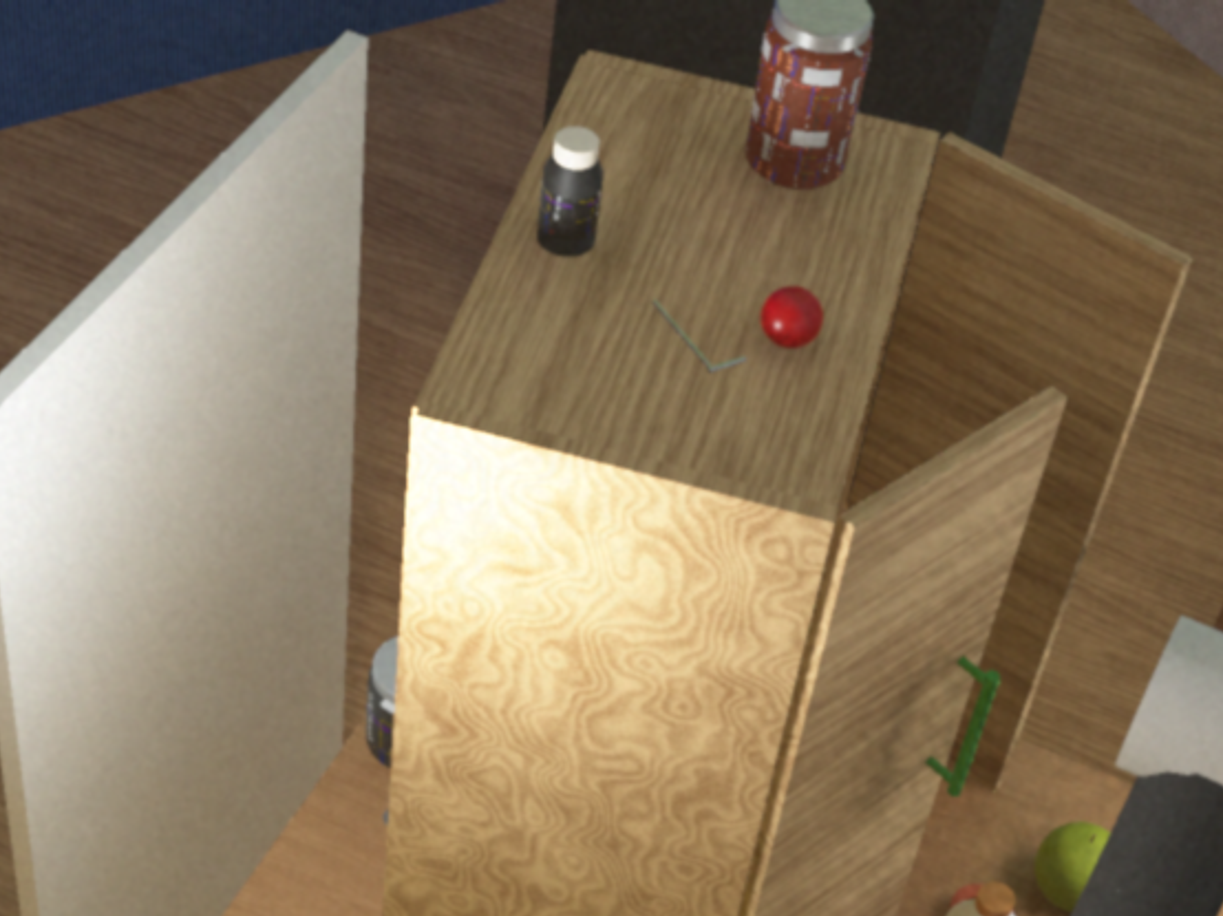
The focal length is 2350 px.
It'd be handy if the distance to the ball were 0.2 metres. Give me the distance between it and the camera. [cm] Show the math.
Physical size ~ 4.1 cm
Edges: (769, 339), (813, 295)
Apparent size = sqrt((813 - 769)**2 + (339 - 295)**2) = 62 px
Depth = focal length * physical size / apparent size = 2350 * 4.1 / 62 = 155.4 cm
